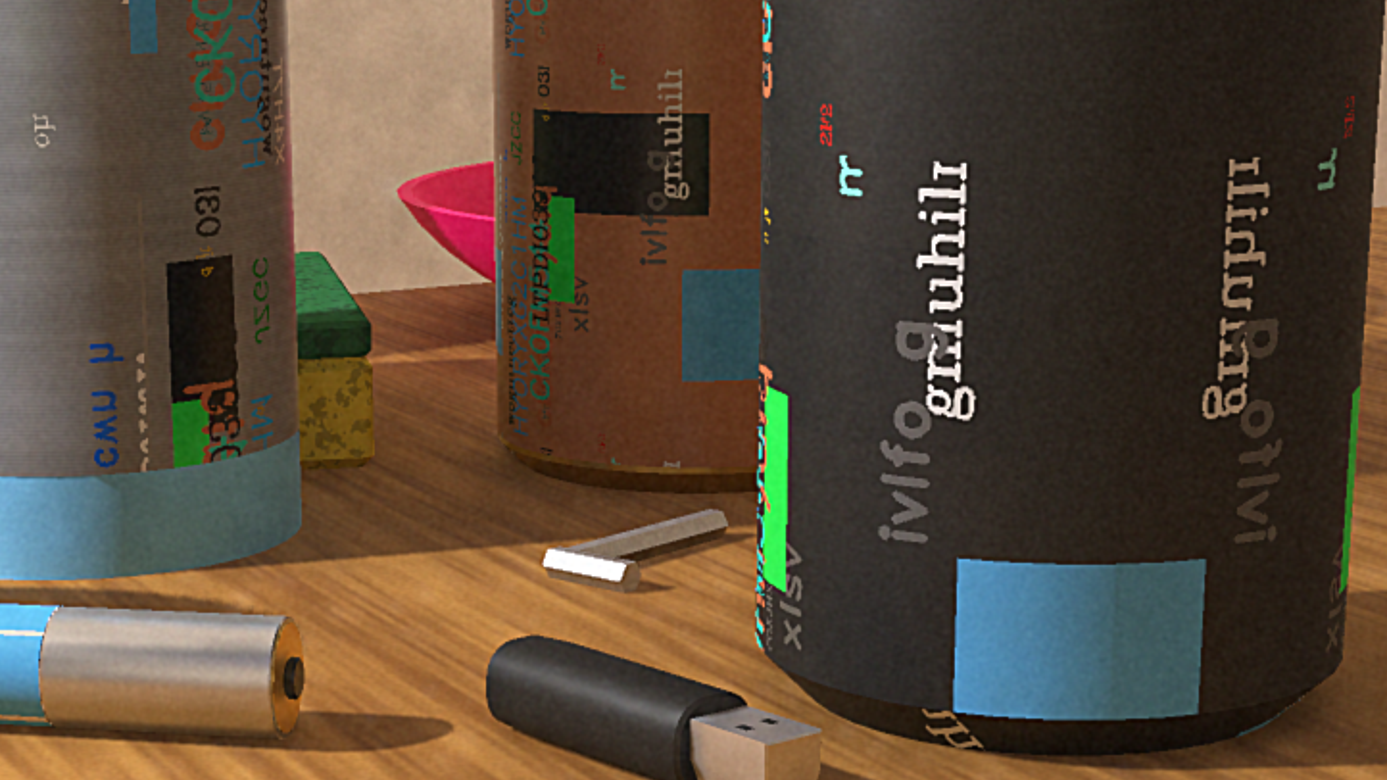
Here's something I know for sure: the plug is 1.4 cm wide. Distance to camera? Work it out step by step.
True size = 1.4 cm, as given
Edge pixels: (636, 773), (668, 672)
Size in the image = √((668 - 636)² + (773 - 672)²) = 106 px
Focal length ≈ 3010 px
Distance = focal length × true size / size in the image = 3010 × 1.4 / 106 = 39.8 cm
